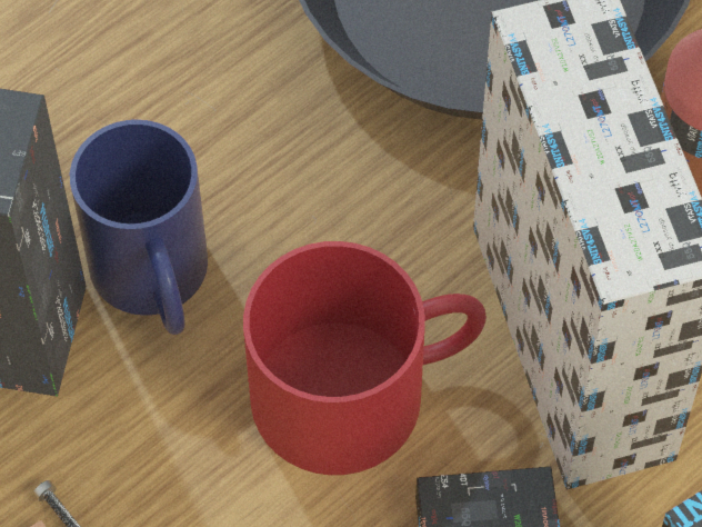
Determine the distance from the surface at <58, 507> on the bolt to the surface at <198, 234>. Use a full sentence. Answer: In the real scene, the surface at <58, 507> on the bolt and the surface at <198, 234> are separated by 16.3 cm, point to point.
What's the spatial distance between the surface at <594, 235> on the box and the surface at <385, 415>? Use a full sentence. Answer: Measured point to point, the surface at <594, 235> on the box and the surface at <385, 415> are 18.1 cm apart.
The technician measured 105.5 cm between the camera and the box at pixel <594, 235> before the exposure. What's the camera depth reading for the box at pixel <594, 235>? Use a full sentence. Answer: Seen from the camera, the box at pixel <594, 235> lies at a depth of 105.5 cm.
